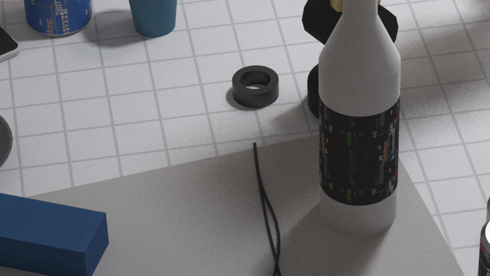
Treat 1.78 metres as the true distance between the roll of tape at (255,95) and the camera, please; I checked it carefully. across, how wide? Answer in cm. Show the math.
Distance = 178.0 cm (as stated)
Edges: (232, 86), (278, 86)
Span in pixels = 278 − 232 = 46 px
Focal length ≈ 1920 px
True span = distance × span in pixels / focal length = 178.0 × 46 / 1920 = 4.3 cm
